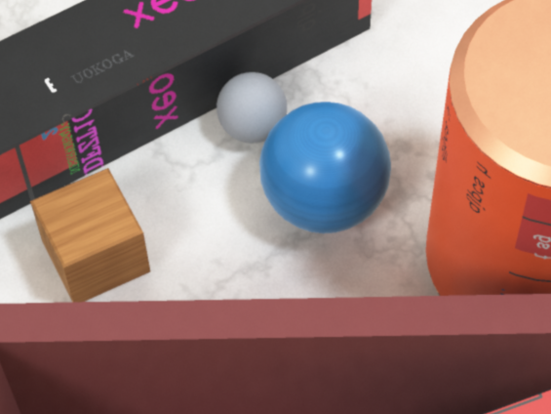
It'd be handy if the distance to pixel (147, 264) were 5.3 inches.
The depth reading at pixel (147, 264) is 21 inches.
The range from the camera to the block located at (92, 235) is 20.2 inches.
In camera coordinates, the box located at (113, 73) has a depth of 21.2 inches.
